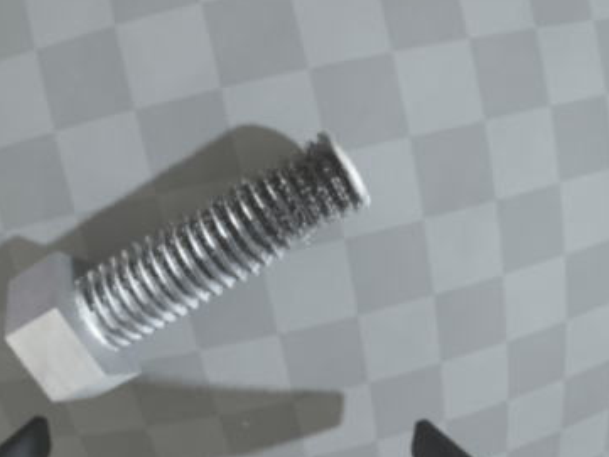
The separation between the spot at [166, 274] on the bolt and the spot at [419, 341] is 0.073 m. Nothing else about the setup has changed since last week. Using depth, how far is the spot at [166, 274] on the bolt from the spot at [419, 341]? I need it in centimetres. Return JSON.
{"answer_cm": 7.3}
